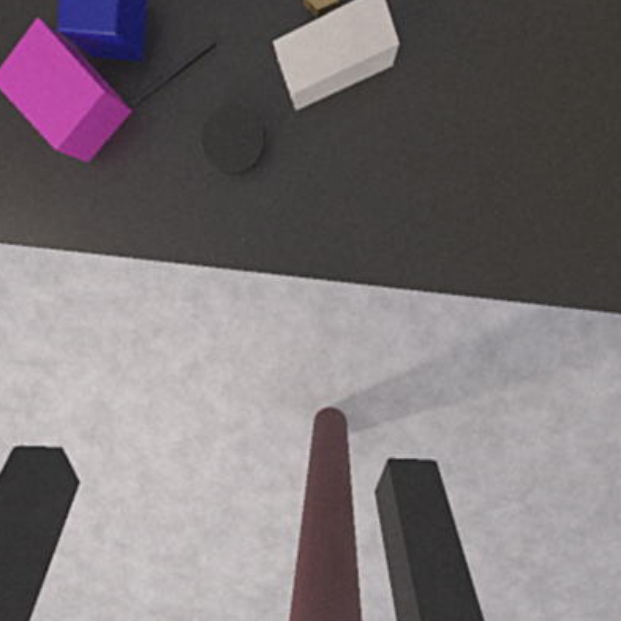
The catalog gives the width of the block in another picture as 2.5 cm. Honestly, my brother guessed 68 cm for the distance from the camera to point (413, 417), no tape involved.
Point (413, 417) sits 116 cm from the camera.
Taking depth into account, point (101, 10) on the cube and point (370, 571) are 135 cm apart.
